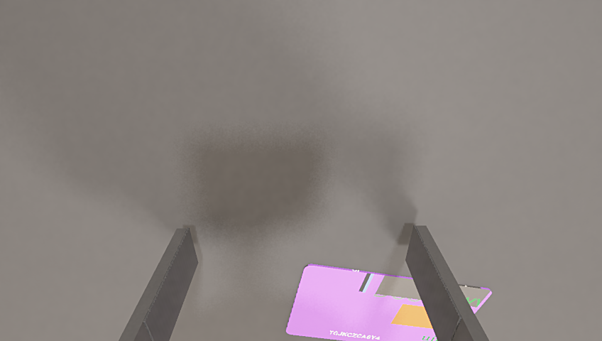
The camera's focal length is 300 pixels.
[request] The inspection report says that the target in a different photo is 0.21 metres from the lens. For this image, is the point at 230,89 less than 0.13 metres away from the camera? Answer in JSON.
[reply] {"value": true}
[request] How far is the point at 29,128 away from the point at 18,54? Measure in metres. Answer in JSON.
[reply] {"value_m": 0.024}
